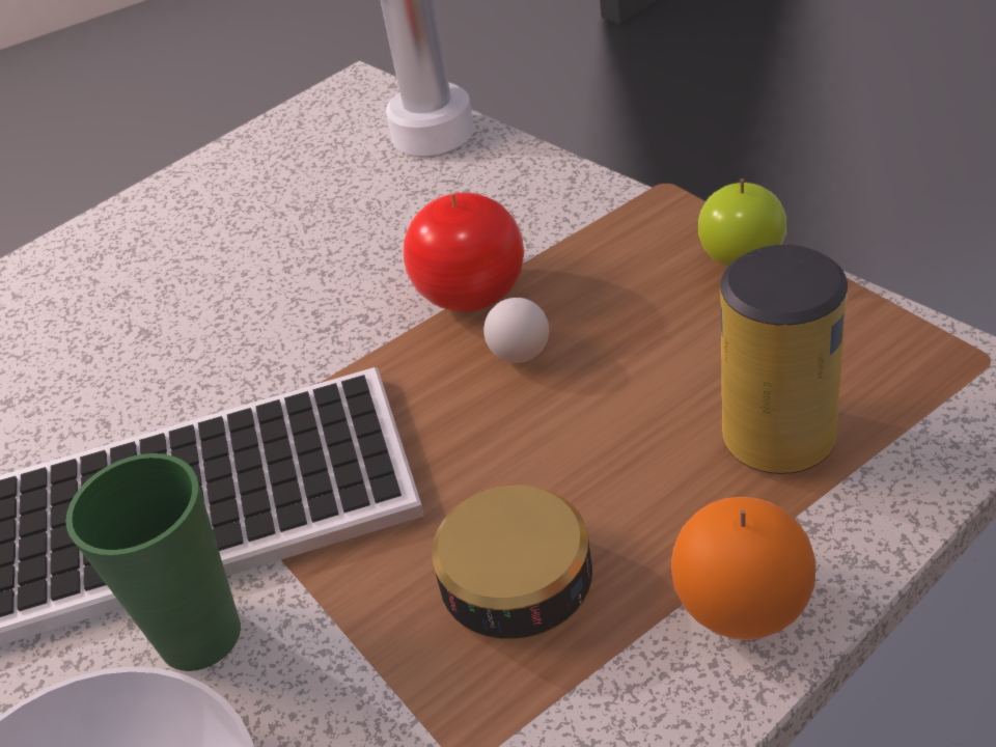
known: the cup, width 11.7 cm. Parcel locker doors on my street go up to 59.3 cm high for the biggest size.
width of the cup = 11.7 cm
